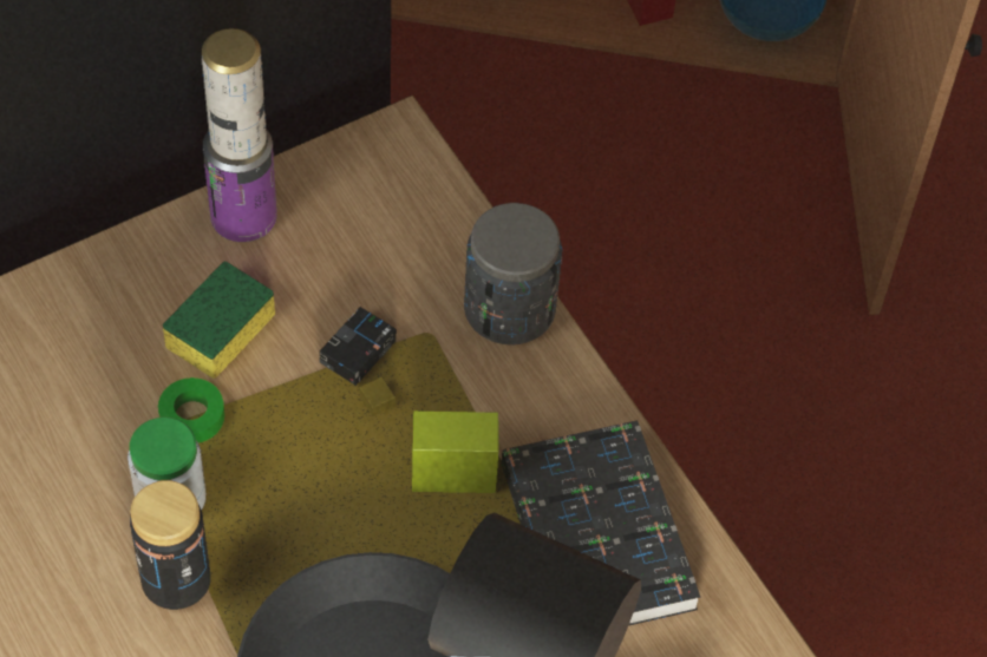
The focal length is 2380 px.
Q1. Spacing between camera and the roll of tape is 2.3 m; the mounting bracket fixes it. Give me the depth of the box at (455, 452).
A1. approximately 2.2 m

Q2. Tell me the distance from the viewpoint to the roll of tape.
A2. 2.3 m

